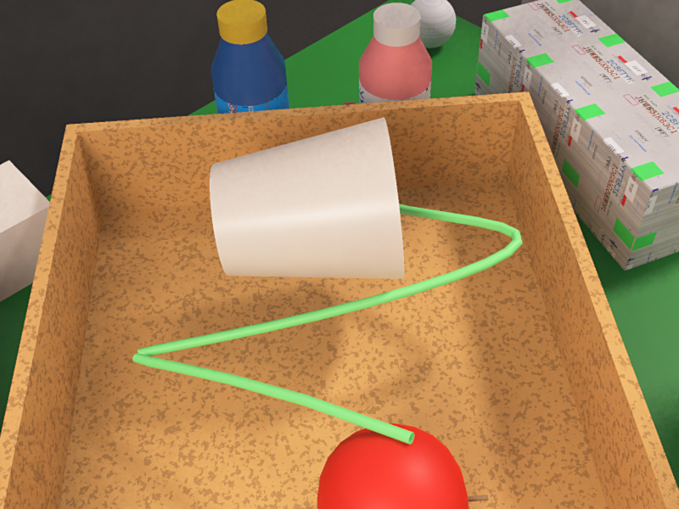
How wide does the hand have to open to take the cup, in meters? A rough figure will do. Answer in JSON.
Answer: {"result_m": 0.1}
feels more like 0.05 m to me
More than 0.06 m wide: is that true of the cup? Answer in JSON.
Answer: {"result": true}
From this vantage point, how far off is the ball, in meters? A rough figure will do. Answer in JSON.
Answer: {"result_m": 0.68}
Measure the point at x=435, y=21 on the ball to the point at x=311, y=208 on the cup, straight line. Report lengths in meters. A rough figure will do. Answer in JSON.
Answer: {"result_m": 0.32}
